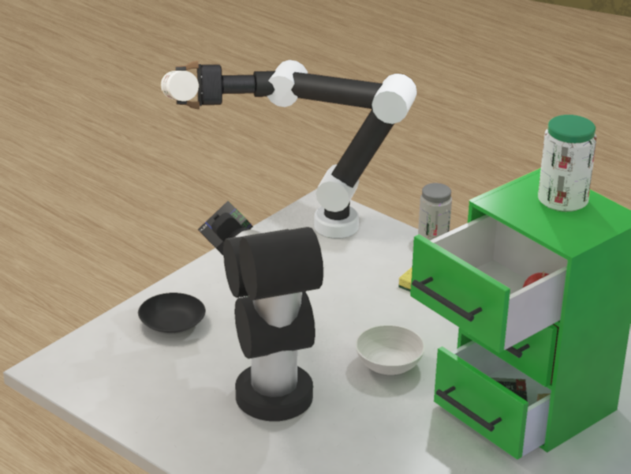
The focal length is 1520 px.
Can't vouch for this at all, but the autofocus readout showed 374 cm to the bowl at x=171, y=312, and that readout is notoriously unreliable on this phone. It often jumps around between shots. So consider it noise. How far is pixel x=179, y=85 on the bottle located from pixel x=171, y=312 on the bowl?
47 cm

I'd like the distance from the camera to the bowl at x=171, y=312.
297 cm

